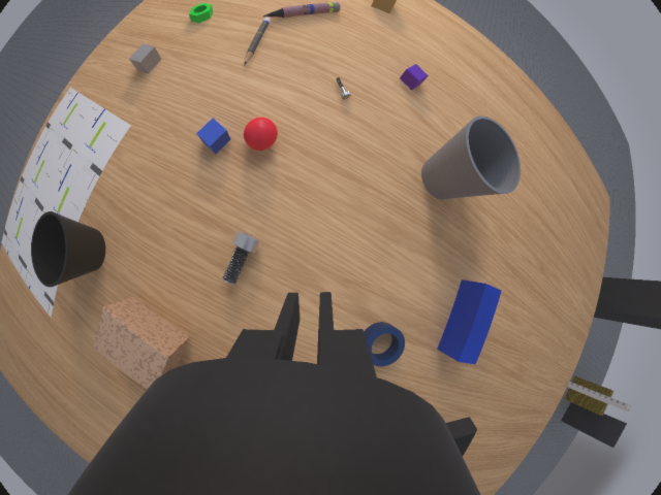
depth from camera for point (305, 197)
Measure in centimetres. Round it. 26 cm
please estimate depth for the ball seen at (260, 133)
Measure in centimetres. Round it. 22 cm
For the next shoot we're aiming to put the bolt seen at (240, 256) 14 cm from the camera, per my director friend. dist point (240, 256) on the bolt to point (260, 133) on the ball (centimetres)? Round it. 12 cm
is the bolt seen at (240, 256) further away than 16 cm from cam yes
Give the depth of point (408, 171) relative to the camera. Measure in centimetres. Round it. 28 cm
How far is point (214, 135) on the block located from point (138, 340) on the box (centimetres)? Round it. 21 cm
